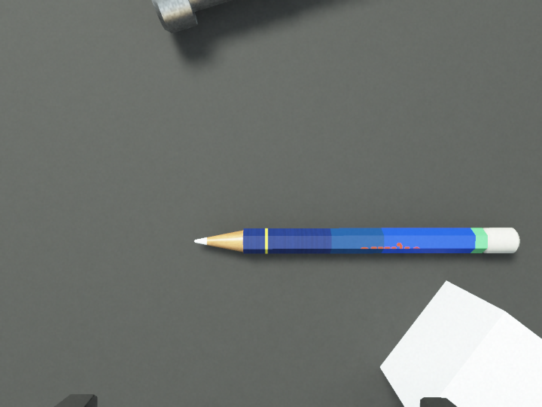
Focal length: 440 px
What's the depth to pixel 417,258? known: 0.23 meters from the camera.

0.23 meters

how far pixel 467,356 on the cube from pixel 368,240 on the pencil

0.067 meters

